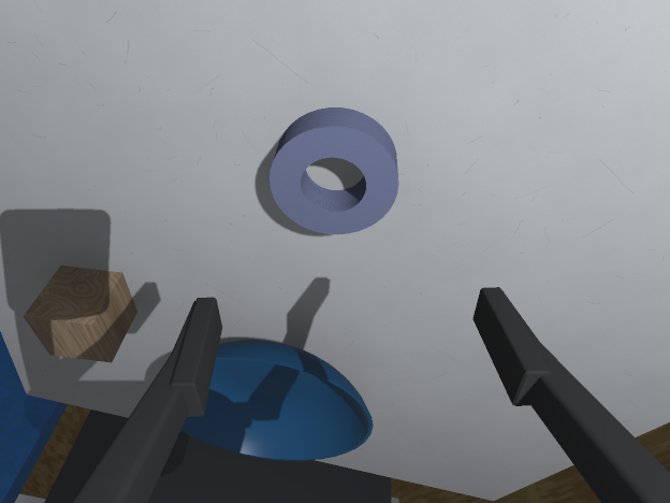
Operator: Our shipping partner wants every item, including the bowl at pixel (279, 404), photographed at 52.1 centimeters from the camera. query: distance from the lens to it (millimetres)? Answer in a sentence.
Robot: The z-distance from the camera to the bowl at pixel (279, 404) is 397 mm.
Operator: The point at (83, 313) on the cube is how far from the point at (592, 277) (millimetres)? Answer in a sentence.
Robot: The 3D distance between the point at (83, 313) on the cube and the point at (592, 277) comes to 317 mm.
